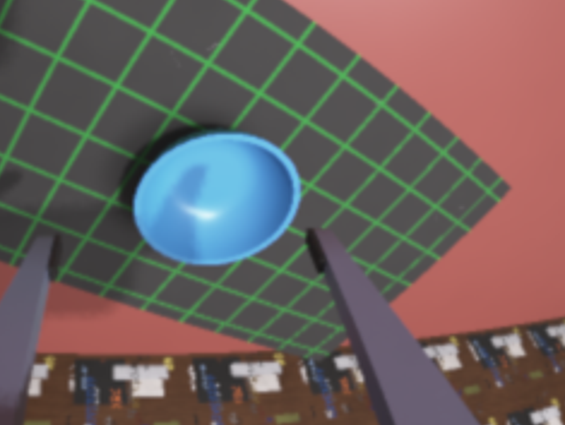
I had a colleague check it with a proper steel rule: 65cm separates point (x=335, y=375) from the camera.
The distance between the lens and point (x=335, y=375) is 65cm.
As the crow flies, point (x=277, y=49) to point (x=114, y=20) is 6cm.
